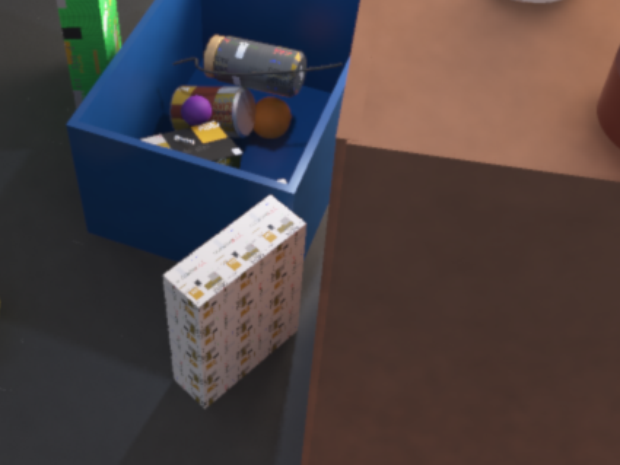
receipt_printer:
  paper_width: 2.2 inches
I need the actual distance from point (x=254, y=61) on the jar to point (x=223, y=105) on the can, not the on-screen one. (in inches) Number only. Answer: 3
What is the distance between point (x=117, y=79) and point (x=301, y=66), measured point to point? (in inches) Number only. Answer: 10.7
